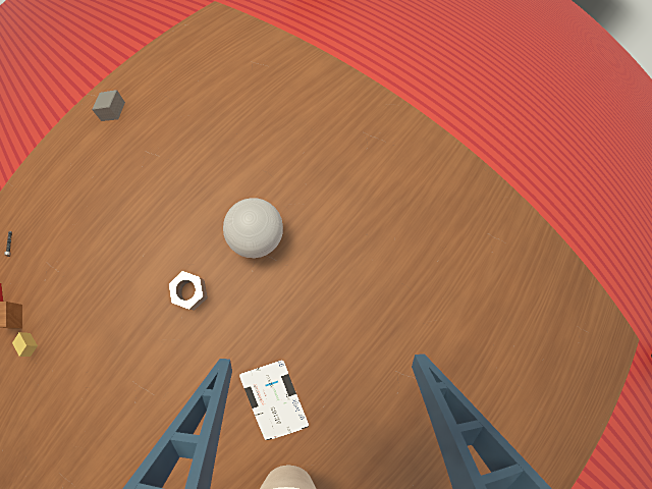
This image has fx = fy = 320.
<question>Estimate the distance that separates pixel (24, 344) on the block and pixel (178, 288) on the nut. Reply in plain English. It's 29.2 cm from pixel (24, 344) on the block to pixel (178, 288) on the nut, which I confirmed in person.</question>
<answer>It comes to 29.2 cm.</answer>
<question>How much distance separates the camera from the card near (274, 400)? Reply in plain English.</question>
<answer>That's 36.8 cm.</answer>
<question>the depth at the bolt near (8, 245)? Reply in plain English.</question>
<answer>It's 36.6 cm away.</answer>
